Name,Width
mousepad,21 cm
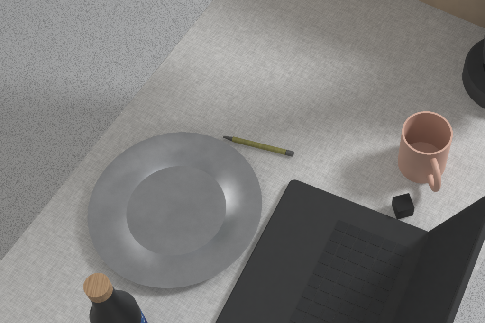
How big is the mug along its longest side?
11 cm
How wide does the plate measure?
26 cm
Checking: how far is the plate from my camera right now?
128 cm
